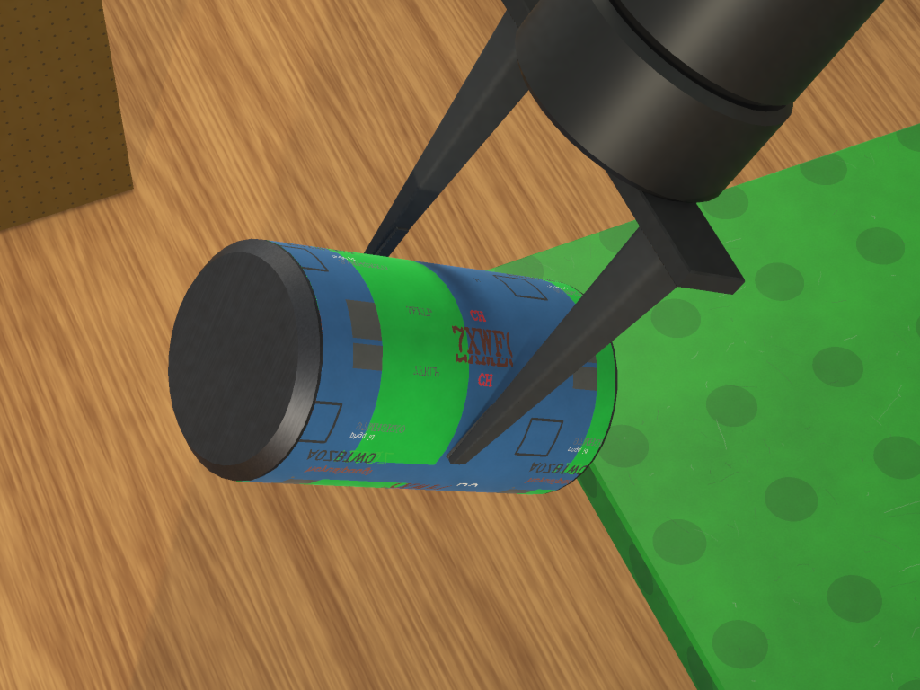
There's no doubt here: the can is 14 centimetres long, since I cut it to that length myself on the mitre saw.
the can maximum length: 14 centimetres
